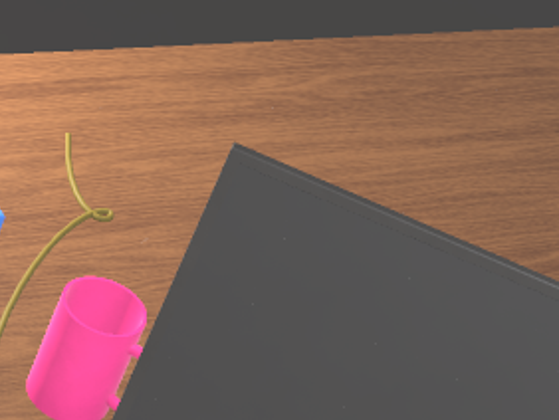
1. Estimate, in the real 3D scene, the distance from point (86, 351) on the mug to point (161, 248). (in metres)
0.28m.
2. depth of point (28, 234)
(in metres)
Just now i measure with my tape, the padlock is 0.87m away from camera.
2.04m.
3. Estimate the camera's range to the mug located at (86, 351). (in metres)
1.82m.
